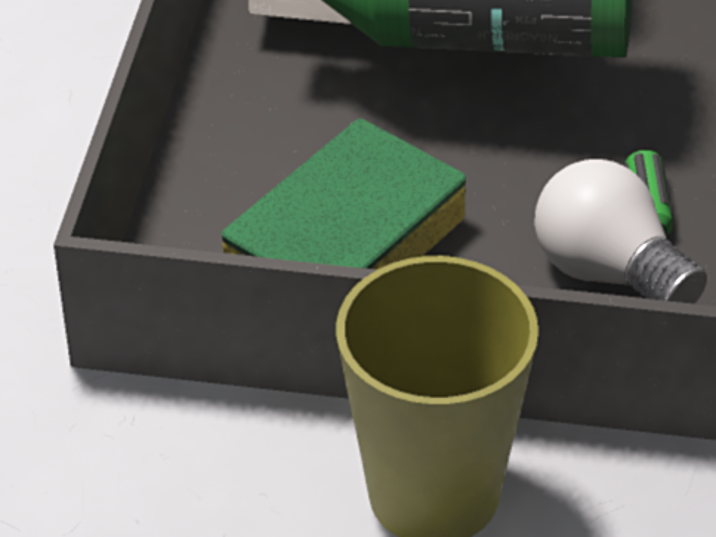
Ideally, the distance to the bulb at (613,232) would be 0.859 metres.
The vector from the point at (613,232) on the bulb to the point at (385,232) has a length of 0.1 metres.
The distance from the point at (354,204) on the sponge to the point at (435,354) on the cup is 0.112 metres.
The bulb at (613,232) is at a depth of 1.032 metres.
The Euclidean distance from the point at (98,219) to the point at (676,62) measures 0.313 metres.
